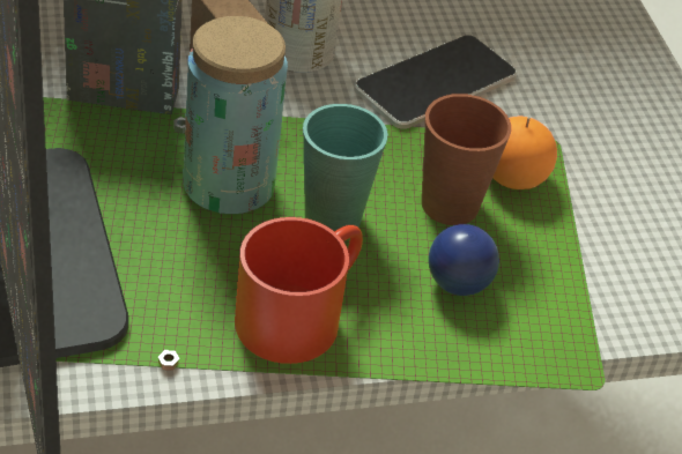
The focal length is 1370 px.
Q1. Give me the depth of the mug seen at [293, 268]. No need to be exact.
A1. roughly 107 cm

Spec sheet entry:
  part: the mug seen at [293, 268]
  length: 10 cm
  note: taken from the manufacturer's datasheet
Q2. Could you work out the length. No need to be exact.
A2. 10 cm

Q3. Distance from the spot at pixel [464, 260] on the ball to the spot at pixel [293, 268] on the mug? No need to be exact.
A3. roughly 12 cm

